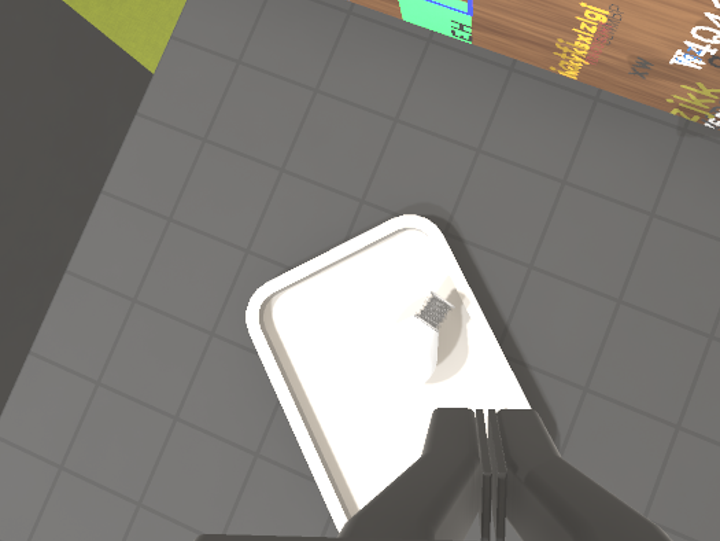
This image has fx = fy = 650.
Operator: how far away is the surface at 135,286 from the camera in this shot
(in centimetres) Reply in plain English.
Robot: Measured from the camera, the surface at 135,286 is 34.2 cm away.
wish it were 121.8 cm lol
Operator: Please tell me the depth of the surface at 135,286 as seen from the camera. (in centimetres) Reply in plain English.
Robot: The surface at 135,286 has a depth from the camera of 34.2 cm.
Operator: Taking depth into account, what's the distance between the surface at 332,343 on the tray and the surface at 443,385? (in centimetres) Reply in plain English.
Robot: From the surface at 332,343 on the tray to the surface at 443,385 it is 5.7 cm.
